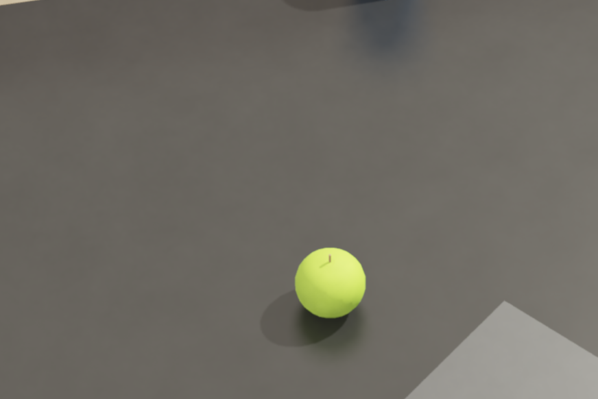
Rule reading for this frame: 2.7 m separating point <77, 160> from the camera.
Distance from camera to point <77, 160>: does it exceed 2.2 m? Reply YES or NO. YES
